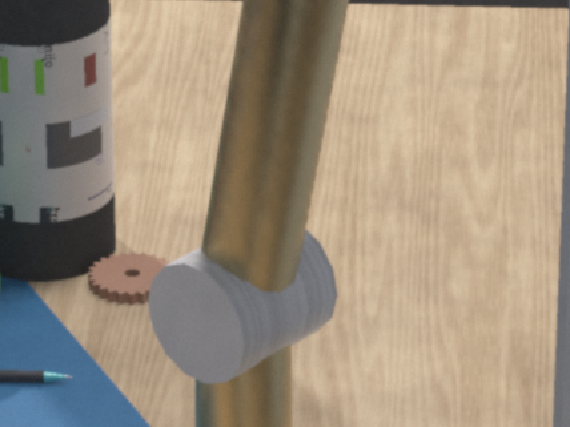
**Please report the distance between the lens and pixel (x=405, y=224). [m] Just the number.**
2.27

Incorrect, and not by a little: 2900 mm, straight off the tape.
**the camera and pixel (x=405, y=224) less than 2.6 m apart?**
No

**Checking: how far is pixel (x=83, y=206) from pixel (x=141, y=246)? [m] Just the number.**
0.09

